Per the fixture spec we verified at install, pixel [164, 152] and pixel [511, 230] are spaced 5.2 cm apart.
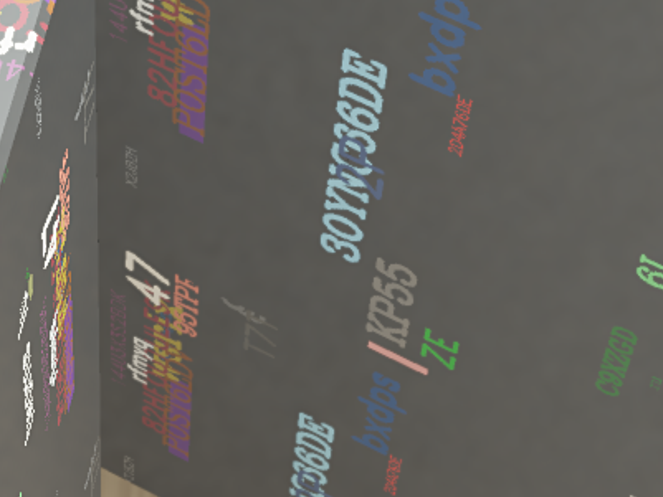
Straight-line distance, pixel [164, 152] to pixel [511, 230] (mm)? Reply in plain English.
Straight line: 52 mm.

